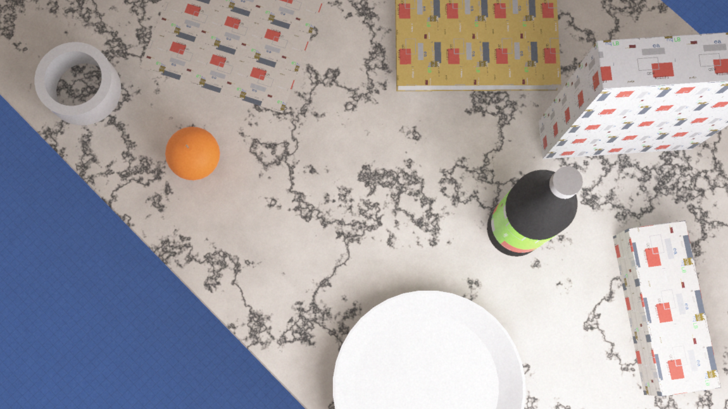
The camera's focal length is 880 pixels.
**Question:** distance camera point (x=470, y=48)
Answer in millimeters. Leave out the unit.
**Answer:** 1204

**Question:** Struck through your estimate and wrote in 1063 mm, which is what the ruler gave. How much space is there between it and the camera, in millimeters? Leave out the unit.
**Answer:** 1063

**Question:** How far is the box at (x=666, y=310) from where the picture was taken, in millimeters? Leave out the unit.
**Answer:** 967

